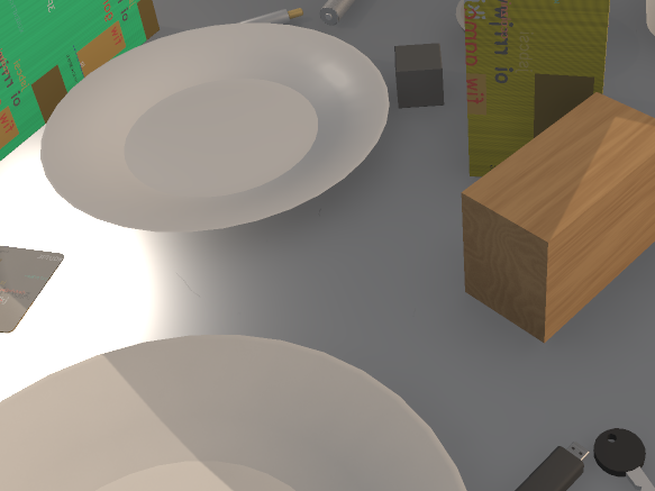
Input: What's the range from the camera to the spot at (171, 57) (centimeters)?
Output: 63cm
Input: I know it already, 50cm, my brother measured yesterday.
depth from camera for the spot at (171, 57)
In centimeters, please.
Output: 50cm
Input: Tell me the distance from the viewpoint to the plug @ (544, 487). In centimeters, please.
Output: 31cm
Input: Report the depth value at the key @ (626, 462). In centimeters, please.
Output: 31cm
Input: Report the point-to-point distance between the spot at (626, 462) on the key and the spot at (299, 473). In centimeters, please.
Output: 10cm
